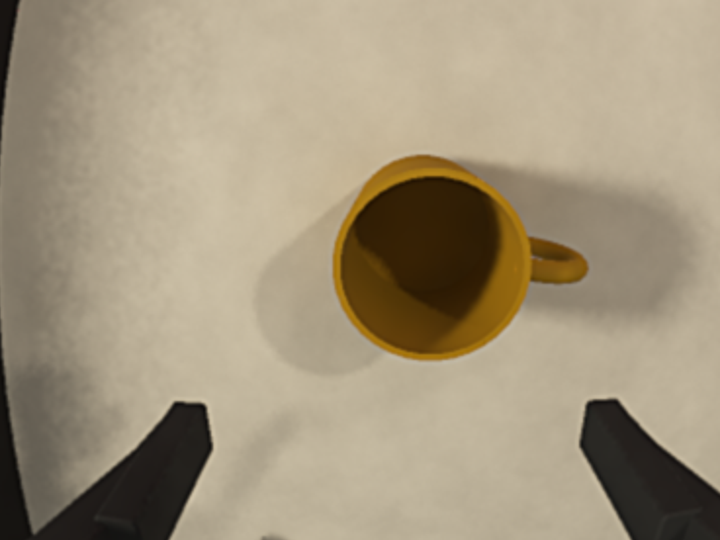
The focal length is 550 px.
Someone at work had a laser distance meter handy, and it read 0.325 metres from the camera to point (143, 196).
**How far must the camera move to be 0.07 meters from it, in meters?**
0.255 meters

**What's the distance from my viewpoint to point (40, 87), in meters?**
0.31 meters

